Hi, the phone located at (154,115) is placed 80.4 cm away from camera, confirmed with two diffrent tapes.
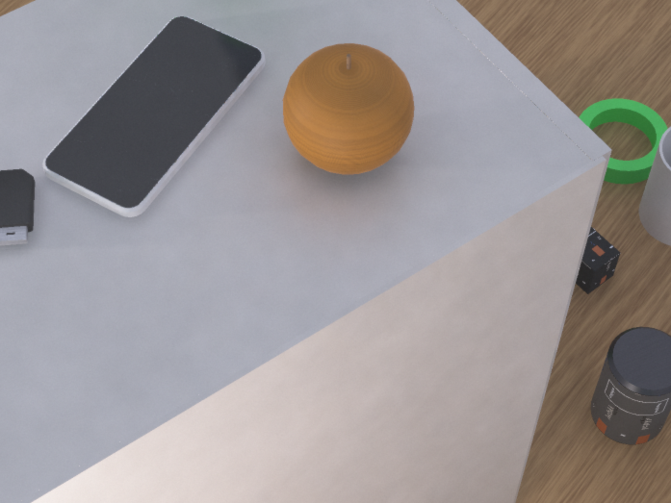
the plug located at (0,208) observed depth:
76.3 cm.
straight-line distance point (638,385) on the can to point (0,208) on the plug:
66.7 cm.
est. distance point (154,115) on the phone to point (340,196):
12.6 cm.
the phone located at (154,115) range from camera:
80.4 cm.
